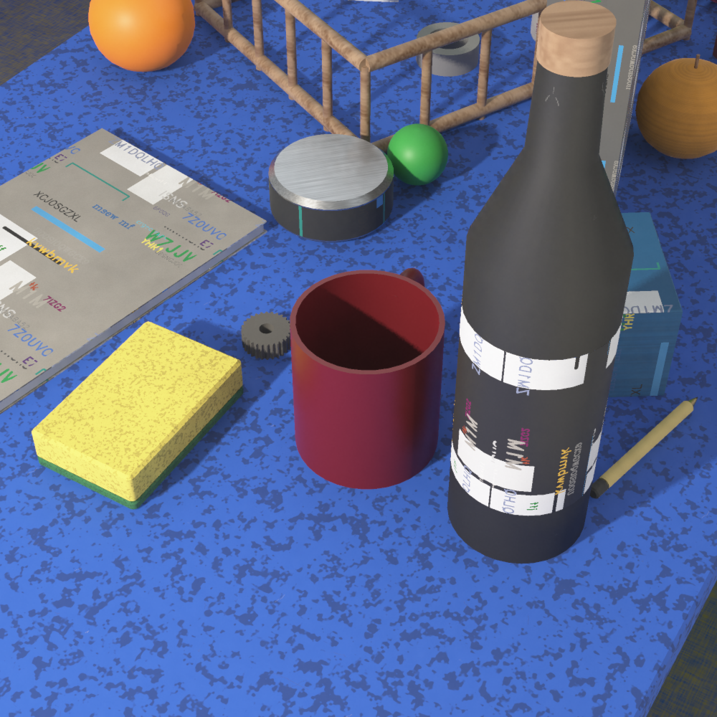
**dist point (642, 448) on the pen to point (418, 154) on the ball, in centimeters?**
~27.6 cm

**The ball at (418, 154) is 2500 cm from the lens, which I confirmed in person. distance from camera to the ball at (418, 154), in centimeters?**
I think there's been a mix-up: it looks like 92.5 cm, not 2500 cm.

